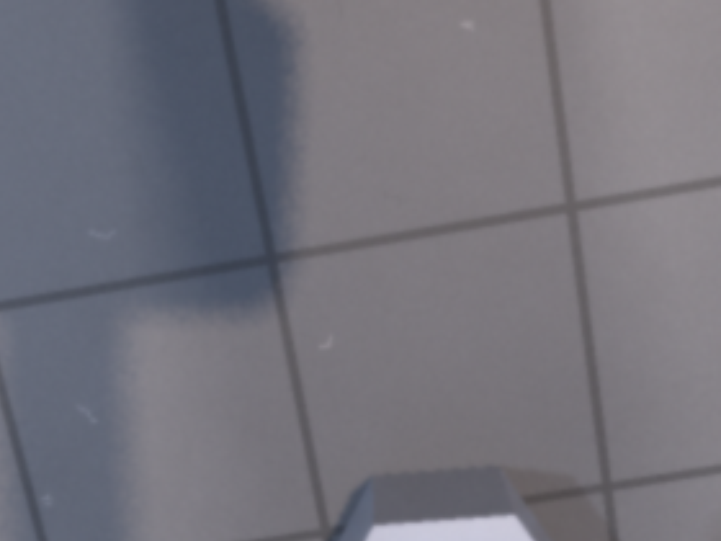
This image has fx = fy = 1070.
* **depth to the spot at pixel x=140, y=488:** 156 mm
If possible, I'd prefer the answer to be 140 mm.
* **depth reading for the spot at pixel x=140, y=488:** 156 mm
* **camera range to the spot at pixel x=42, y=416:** 154 mm
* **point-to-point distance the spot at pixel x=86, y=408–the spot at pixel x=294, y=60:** 58 mm
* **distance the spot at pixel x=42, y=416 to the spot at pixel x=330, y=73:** 64 mm
